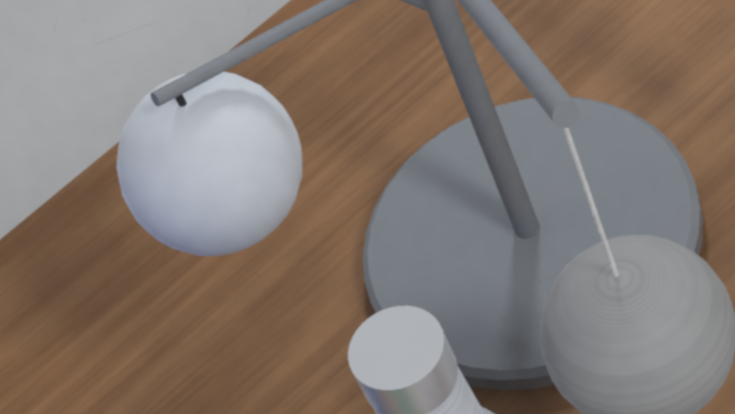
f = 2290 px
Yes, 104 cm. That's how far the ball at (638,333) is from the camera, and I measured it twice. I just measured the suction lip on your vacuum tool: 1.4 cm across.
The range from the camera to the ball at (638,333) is 104 cm.
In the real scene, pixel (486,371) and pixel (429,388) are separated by 36 cm, point to point.
